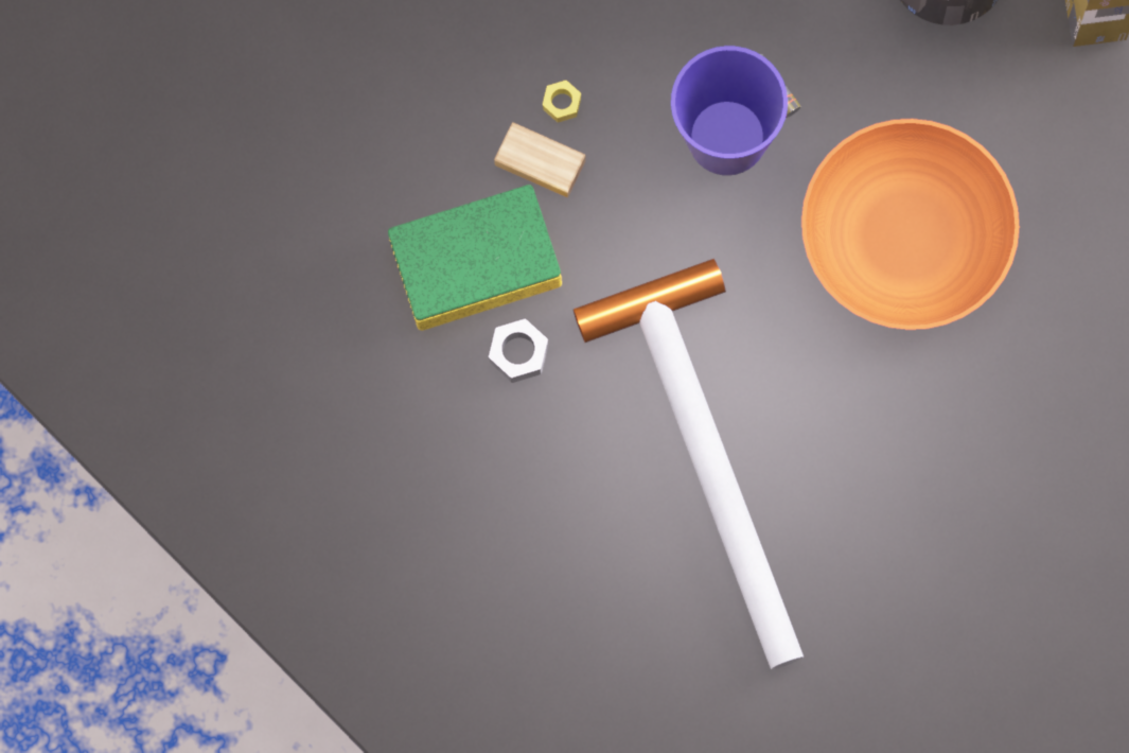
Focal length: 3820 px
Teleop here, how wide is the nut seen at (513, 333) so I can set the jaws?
4 centimetres, roughly.
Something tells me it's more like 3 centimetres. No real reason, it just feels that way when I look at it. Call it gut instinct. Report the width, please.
Something like 4 centimetres.
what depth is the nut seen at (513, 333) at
About 279 centimetres from the camera.
